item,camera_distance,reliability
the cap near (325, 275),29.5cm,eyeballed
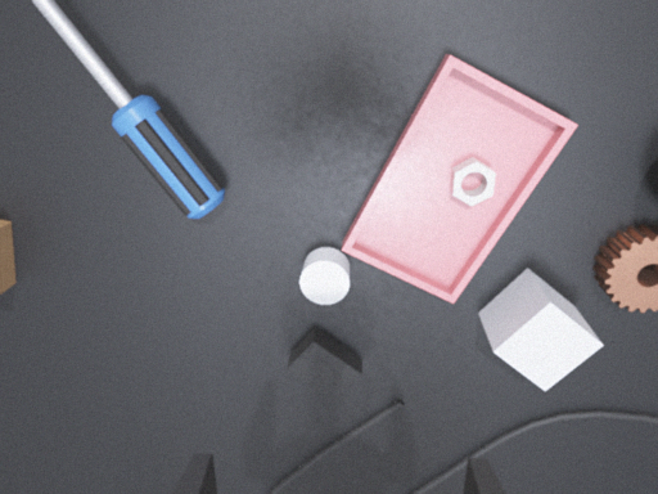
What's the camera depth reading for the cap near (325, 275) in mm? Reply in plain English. The cap near (325, 275) sits 269 millimetres from the camera.
